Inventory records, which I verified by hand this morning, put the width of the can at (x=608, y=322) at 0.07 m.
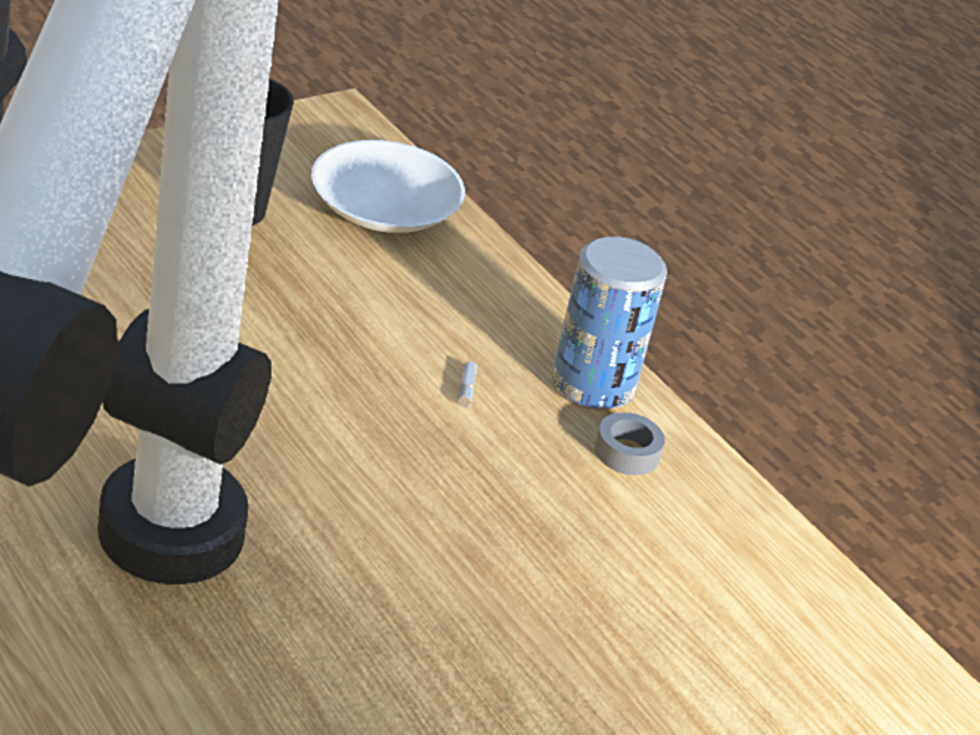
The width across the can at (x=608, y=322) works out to 0.07 m.
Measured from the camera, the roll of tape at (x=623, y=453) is 1.62 m away.
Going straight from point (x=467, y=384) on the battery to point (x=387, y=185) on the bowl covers 0.31 m.
